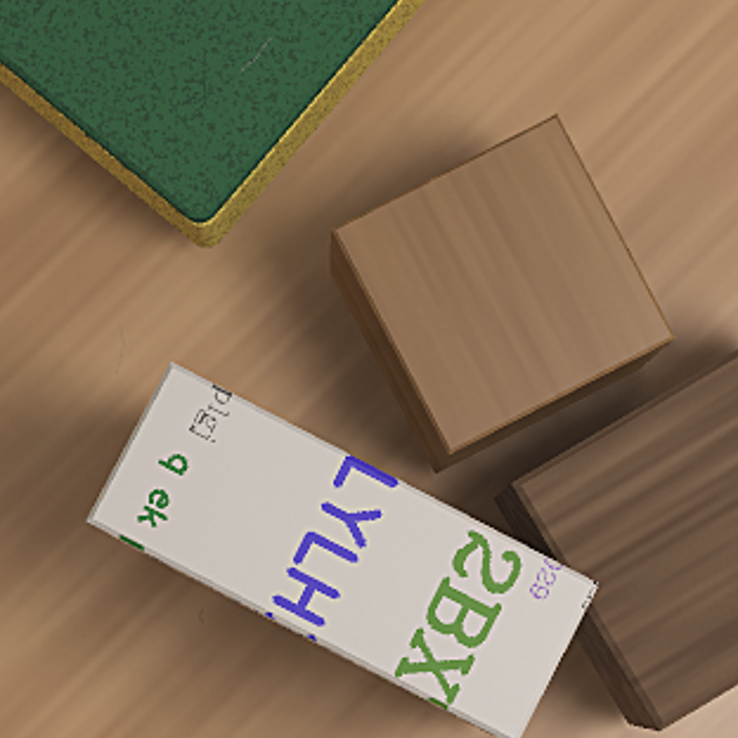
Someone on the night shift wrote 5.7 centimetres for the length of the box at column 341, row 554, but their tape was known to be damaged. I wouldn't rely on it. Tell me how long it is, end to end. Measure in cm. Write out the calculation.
Distance ≈ 34.3 cm
Endpoints: (129, 443), (557, 665)
Span in the image = √((557 − 129)² + (665 − 443)²) = 482 px
Focal length ≈ 2230 px
Real span = distance × span in the image / focal length = 34.3 × 482 / 2230 = 7.4 cm
